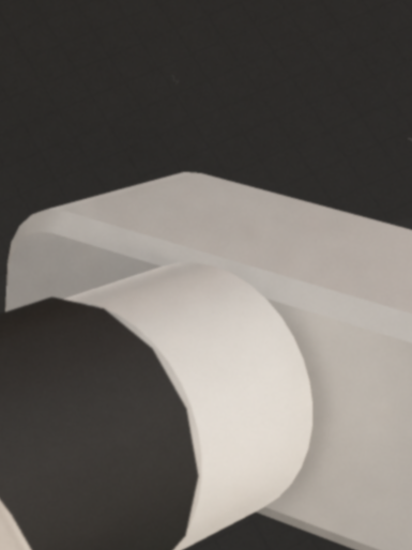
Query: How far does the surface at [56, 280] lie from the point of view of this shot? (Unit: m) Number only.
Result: 0.398
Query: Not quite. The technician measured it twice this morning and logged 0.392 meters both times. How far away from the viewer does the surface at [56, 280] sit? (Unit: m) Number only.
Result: 0.392
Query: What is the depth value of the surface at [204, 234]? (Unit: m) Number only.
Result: 0.384
